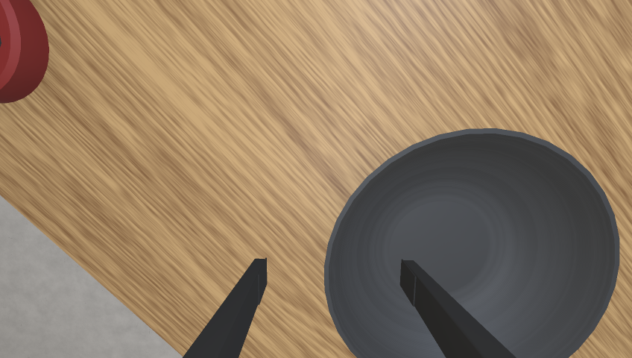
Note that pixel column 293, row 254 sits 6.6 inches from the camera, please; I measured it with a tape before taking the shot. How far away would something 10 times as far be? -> It works out to 66 inches.
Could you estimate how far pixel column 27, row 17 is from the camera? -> 5.5 inches from the camera.
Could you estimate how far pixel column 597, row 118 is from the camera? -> 5.9 inches.
